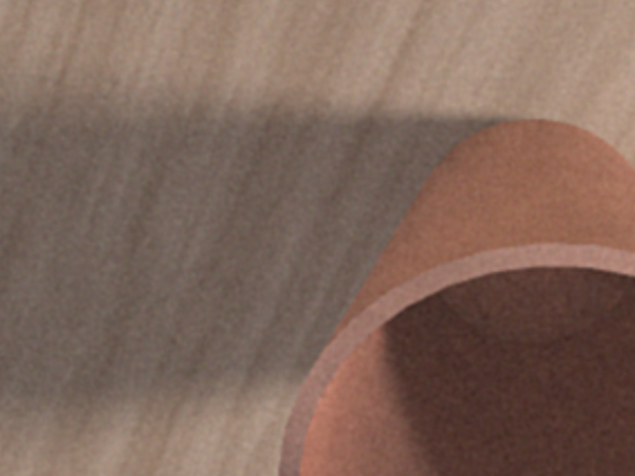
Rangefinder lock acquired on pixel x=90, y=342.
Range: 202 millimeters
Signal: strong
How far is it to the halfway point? 101 millimeters
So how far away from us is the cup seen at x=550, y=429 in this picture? 165 millimeters
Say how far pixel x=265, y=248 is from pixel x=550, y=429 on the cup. 56 millimeters
